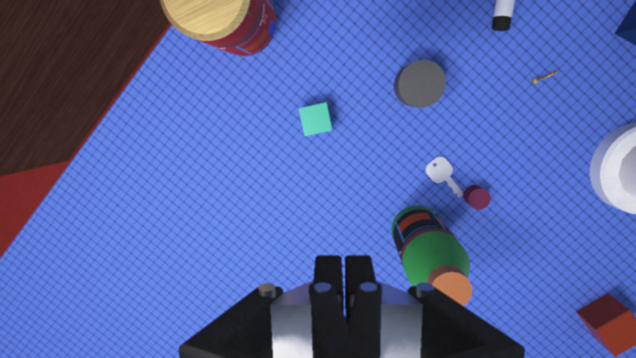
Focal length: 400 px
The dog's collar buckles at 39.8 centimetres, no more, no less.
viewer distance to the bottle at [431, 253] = 32 centimetres
